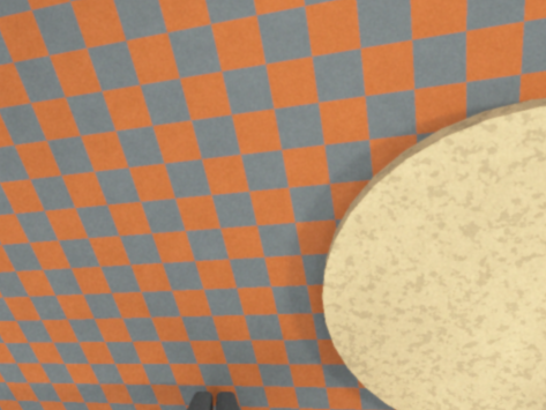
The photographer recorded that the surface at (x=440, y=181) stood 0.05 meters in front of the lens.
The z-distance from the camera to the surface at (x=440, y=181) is 0.05 meters.
